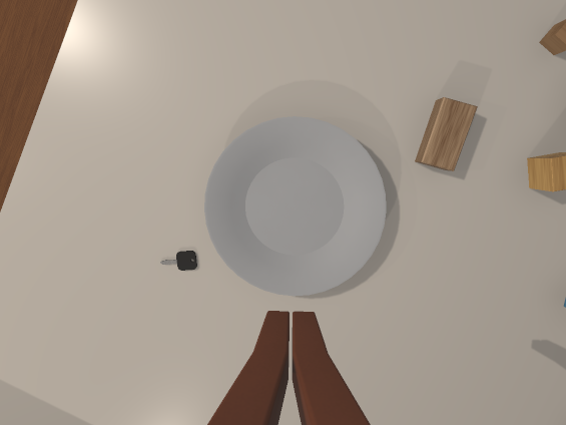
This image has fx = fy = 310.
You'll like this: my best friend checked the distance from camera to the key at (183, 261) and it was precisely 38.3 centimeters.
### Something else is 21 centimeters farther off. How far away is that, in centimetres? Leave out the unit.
59.3

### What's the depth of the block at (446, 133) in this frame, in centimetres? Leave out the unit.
32.3

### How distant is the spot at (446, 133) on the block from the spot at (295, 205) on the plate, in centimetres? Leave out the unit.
17.7

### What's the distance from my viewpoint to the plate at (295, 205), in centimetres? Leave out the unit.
36.3

